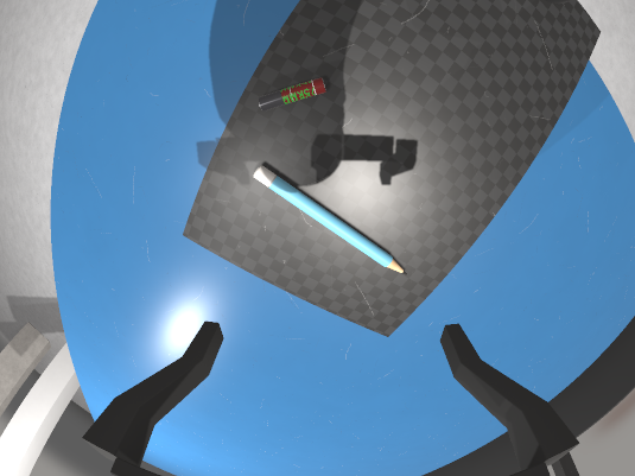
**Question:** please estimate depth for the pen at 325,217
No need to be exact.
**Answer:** 20 centimetres

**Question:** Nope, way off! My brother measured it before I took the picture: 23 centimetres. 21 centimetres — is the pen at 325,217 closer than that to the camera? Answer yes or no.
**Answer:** no

